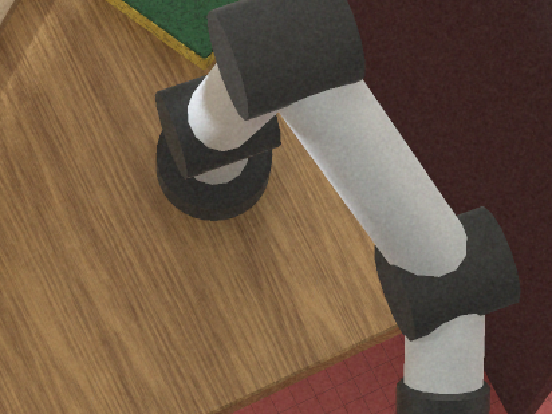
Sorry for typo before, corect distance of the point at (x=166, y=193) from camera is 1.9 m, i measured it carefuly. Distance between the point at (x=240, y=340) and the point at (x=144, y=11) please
0.3 m

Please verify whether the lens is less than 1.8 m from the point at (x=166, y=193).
no

